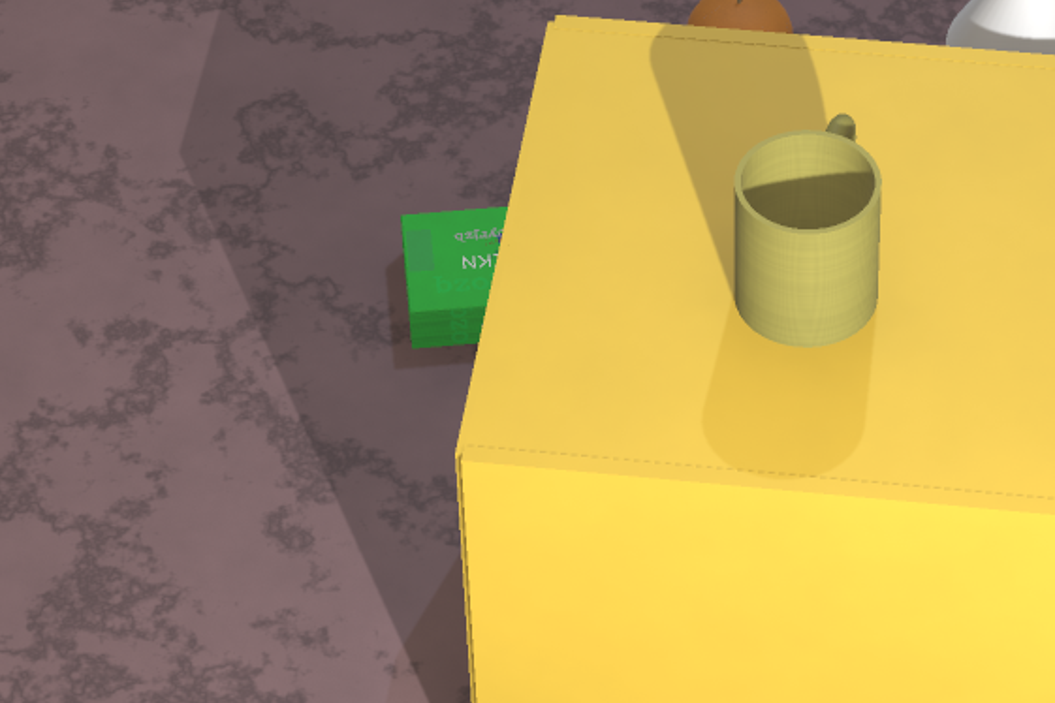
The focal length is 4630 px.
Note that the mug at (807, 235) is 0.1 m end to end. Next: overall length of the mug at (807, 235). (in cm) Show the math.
True size = 10.0 cm (as stated)
Answer: 10.0 cm
